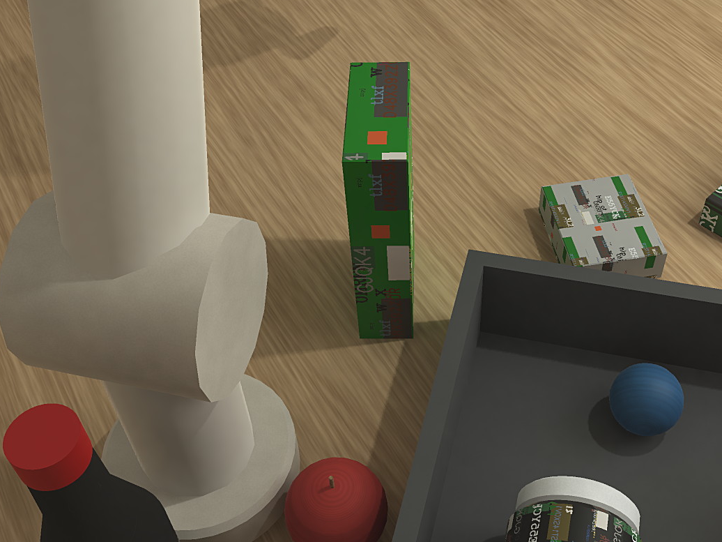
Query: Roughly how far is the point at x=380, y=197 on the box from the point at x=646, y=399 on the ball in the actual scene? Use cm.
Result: 20.9 centimeters
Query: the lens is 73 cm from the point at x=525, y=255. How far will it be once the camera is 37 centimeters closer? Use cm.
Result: 36 centimeters
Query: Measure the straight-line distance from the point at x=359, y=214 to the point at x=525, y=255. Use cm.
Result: 19.3 centimeters
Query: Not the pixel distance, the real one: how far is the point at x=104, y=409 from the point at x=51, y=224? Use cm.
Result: 23.8 centimeters
